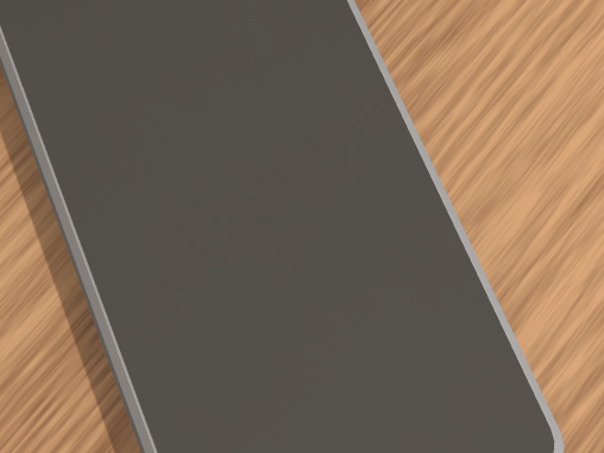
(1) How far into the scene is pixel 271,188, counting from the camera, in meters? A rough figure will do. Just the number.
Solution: 0.48
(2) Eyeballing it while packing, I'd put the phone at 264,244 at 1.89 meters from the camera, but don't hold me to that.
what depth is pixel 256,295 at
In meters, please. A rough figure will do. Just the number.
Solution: 0.46
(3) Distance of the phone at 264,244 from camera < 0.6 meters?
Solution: yes
